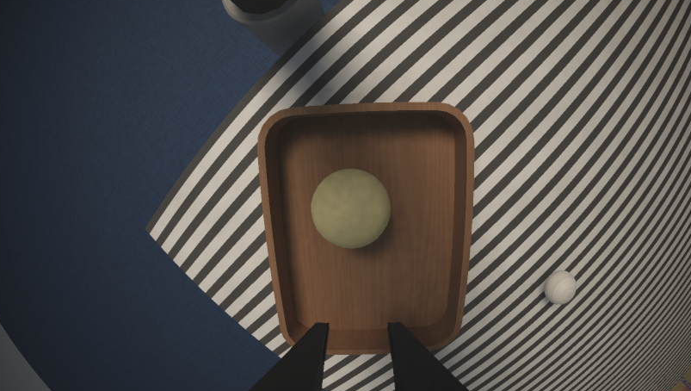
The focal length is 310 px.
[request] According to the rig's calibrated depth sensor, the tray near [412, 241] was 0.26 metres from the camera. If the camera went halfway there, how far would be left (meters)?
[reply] That comes to 0.13 metres.
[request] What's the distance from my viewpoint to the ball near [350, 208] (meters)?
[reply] It's 0.198 metres away.
